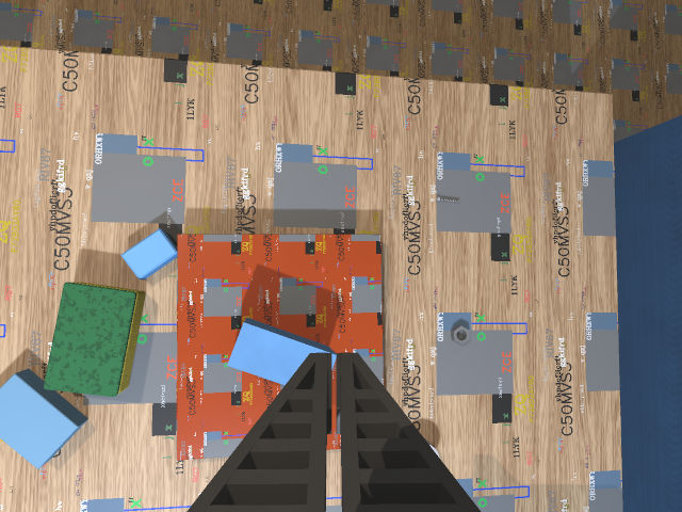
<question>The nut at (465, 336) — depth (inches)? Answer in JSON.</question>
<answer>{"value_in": 18.2}</answer>
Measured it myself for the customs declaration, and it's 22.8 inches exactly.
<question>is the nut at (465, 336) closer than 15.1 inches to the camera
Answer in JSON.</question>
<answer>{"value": false}</answer>
